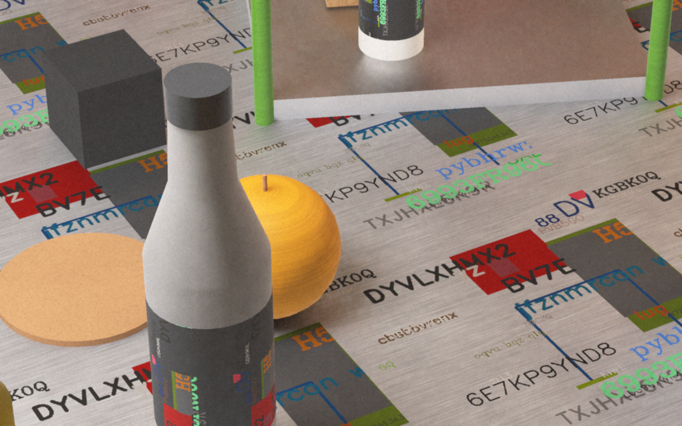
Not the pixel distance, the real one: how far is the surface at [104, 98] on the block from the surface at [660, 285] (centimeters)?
Around 35.2 cm, point to point.
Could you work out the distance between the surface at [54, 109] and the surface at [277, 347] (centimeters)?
Around 25.8 cm.
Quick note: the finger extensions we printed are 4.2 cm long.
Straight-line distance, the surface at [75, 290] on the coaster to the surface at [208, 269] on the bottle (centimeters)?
My estimate is 24.1 cm.
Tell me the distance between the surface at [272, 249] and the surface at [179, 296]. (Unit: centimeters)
Straight line: 15.7 cm.
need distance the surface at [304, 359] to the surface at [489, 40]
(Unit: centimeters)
~33.7 cm
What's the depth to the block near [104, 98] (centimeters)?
It's 123.2 cm away.
